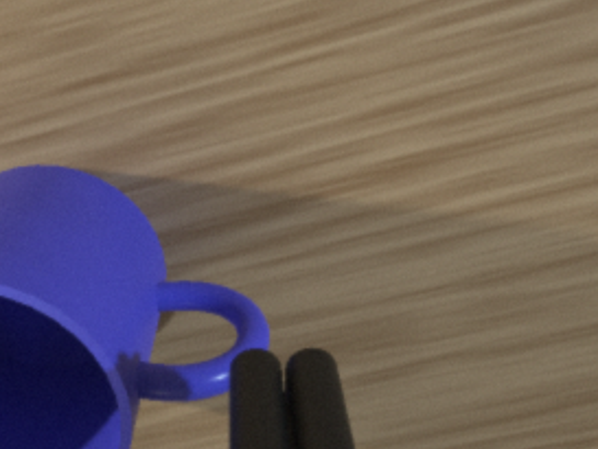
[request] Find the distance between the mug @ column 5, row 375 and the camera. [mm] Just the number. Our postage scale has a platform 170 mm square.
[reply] 271
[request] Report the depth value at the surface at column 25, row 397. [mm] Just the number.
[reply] 265
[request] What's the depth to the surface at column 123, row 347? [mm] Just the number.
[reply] 202
